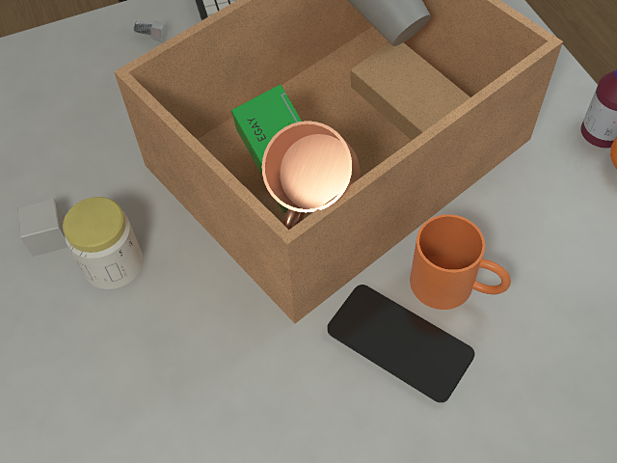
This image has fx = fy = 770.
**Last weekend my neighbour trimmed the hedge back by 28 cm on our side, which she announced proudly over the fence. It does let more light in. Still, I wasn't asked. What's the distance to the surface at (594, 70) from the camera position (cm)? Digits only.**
199.7

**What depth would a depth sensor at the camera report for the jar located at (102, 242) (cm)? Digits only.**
82

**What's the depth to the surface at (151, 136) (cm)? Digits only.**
88.6

